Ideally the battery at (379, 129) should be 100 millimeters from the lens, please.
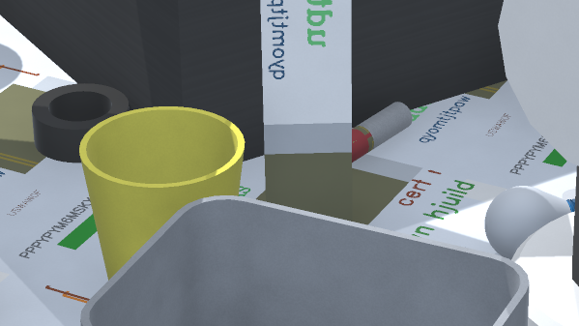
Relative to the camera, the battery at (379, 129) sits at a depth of 1178 millimeters.
